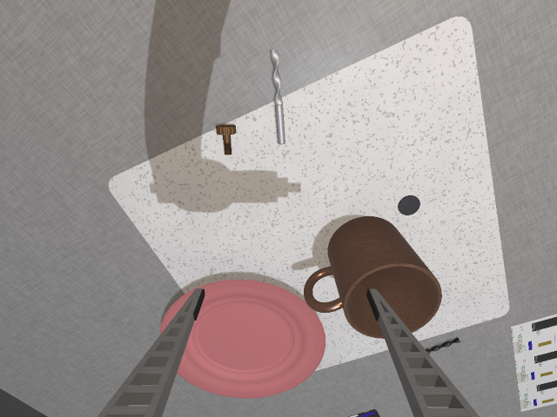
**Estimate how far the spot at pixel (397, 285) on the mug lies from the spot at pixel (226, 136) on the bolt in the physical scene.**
Straight-line distance, the spot at pixel (226, 136) on the bolt to the spot at pixel (397, 285) on the mug: 9.8 in.

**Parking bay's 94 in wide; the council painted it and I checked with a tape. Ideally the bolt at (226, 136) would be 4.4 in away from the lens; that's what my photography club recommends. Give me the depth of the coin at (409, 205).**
Along the camera's viewing axis, the coin at (409, 205) is 12.6 in out.

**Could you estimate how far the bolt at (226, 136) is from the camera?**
Relative to the camera, the bolt at (226, 136) sits at a depth of 10.9 in.

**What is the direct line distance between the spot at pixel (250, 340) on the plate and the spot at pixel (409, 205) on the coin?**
The segment joining the spot at pixel (250, 340) on the plate and the spot at pixel (409, 205) on the coin has a length of 11 in.

